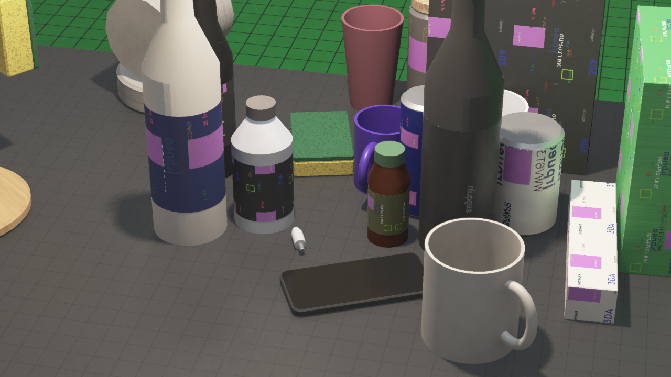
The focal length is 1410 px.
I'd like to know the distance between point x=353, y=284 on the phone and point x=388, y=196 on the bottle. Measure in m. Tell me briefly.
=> approx 0.1 m
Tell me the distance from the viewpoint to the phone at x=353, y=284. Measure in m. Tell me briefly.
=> Depth: 1.4 m.
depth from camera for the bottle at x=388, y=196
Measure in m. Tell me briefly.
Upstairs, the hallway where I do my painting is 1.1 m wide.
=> Somewhere near 1.4 m.
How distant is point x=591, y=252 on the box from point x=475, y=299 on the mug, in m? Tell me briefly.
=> Approximately 0.2 m.
